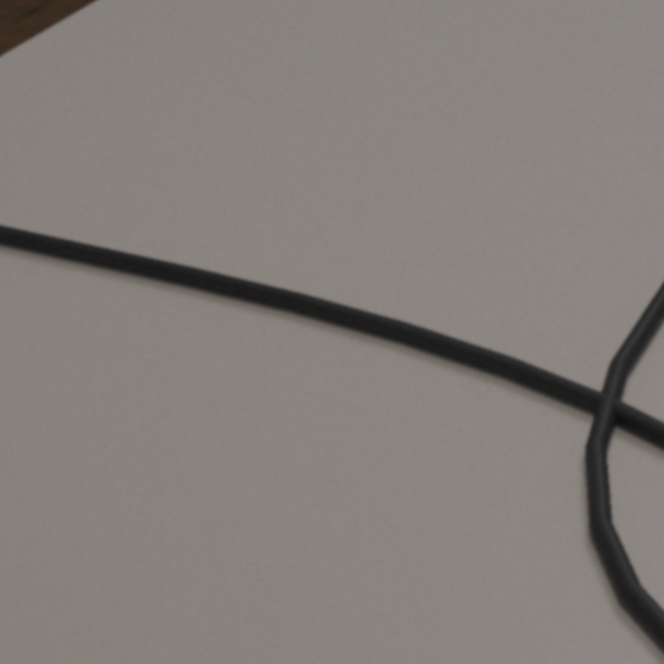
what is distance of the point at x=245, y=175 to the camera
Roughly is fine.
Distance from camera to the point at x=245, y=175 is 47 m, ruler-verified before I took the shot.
It looks closer to 47 centimetres, so I'd double-check that 47 m.
